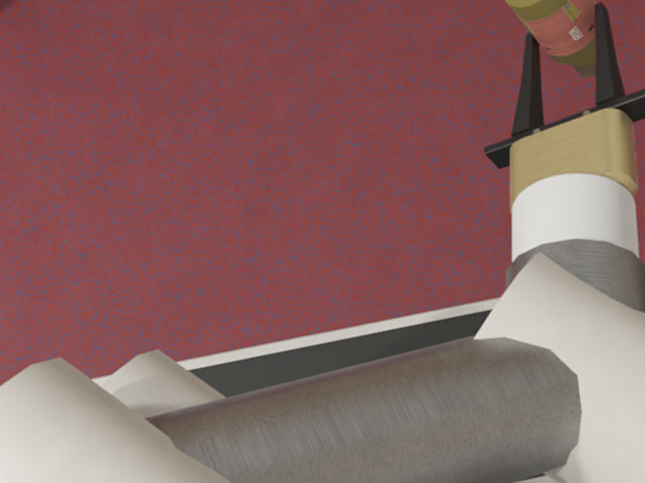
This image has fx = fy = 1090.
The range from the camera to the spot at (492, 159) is 73 cm.
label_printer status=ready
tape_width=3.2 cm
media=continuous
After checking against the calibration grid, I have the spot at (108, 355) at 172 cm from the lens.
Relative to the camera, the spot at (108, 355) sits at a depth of 172 cm.
